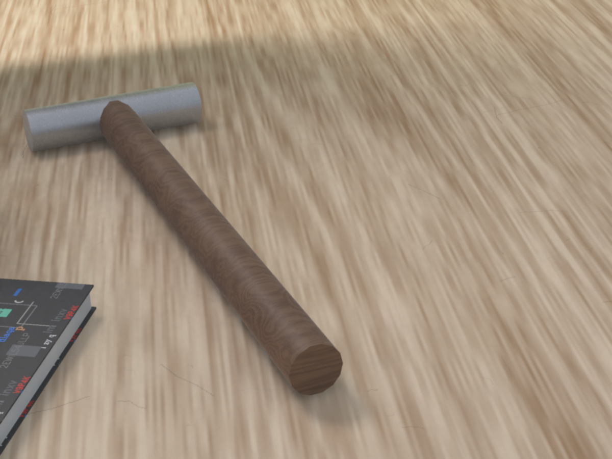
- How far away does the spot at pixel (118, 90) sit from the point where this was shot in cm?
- 88.5 centimeters.
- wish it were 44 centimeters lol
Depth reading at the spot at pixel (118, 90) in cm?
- 88.5 centimeters.
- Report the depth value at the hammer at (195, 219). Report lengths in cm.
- 64.3 centimeters.
